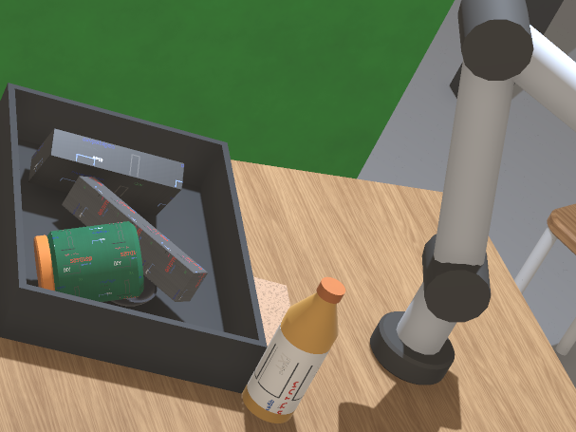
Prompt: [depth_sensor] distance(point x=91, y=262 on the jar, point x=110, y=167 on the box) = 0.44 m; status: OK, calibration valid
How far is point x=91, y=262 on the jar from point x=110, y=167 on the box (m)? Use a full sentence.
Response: The 3D distance between point x=91, y=262 on the jar and point x=110, y=167 on the box comes to 0.44 m.

